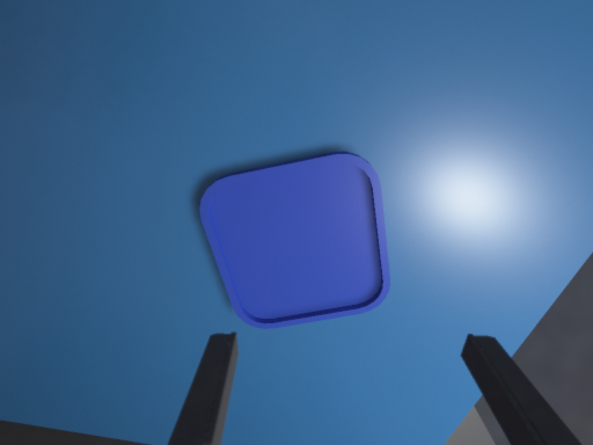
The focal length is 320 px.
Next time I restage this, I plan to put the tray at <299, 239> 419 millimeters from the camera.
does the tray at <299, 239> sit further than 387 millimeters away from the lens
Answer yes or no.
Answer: No
